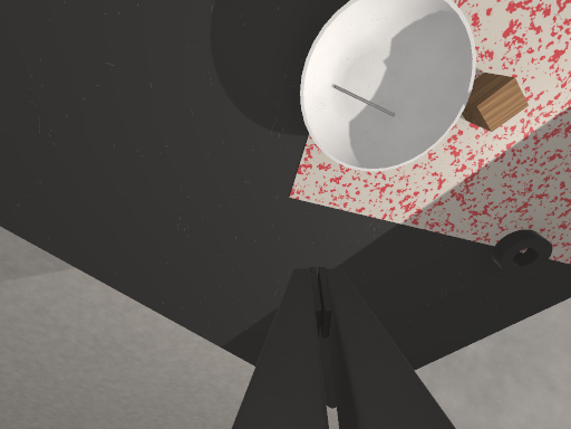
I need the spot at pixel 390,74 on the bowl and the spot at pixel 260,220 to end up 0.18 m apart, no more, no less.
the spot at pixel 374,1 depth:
0.231 m
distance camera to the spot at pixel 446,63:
0.262 m
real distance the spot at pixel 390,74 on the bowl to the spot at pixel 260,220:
0.218 m
